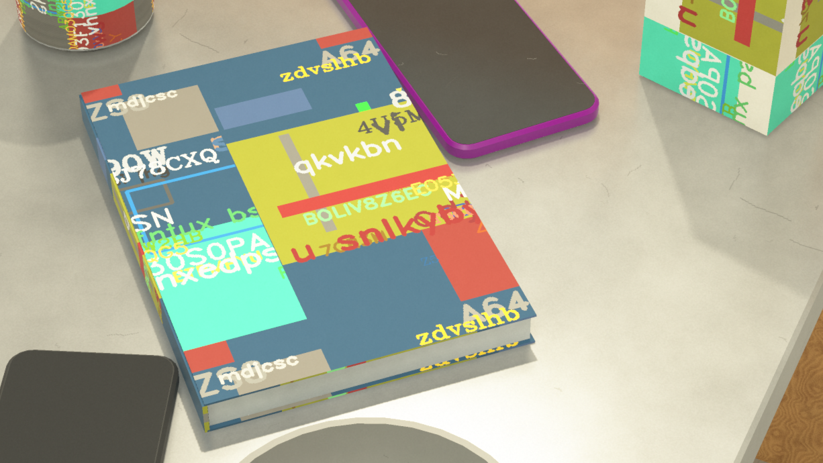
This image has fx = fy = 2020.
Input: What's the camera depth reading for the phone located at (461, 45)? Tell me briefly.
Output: About 951 millimetres.
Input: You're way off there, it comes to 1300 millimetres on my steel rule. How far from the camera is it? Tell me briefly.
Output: You said it's 1300 millimetres.
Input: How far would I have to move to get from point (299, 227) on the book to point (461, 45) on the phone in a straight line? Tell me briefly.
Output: I get 207 millimetres.
